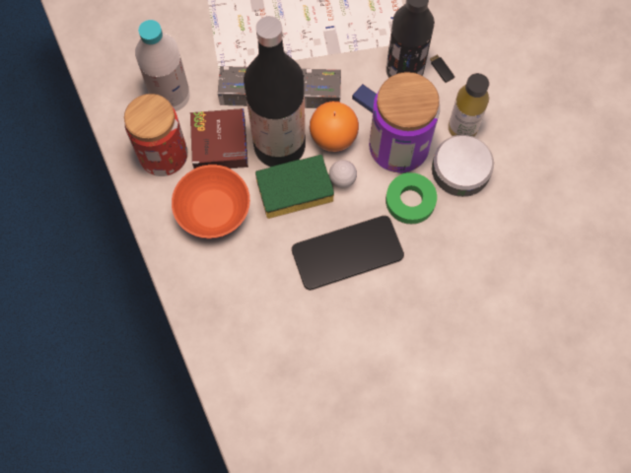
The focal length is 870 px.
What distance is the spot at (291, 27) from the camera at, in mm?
1342 millimeters
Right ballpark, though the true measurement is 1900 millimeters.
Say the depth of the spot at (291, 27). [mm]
1900 millimeters
